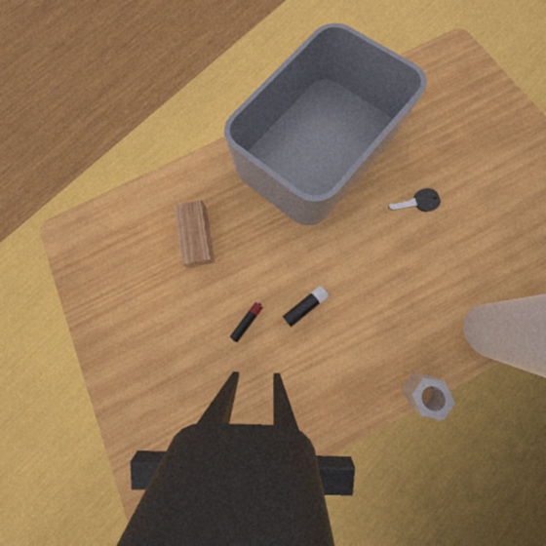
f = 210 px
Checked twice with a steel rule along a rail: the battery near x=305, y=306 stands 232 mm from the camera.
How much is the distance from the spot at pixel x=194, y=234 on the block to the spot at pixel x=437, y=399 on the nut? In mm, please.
315 millimetres.
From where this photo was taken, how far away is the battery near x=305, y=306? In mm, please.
232 millimetres.
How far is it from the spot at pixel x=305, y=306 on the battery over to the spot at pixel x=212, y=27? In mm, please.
2088 millimetres.
